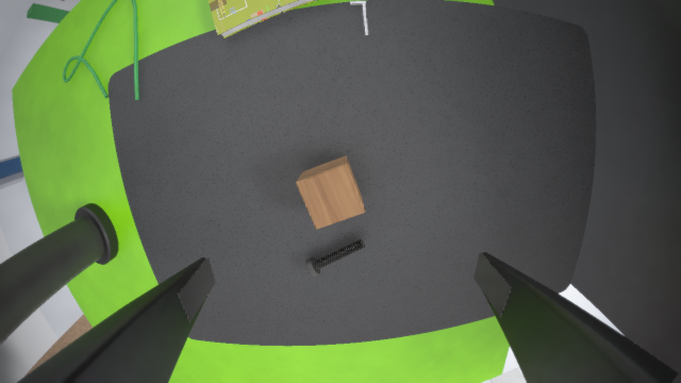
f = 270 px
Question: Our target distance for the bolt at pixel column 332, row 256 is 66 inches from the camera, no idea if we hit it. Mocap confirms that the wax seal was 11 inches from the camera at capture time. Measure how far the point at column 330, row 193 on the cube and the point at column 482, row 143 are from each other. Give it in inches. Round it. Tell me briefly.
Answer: It's about 6 inches.

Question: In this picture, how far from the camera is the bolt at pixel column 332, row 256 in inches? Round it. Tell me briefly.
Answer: The bolt at pixel column 332, row 256 sits about 10 inches away.

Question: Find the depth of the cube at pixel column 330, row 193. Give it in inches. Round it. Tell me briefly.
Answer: Close to 8 inches.

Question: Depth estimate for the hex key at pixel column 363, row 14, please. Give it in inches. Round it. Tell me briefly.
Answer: Estimated at 8 inches.

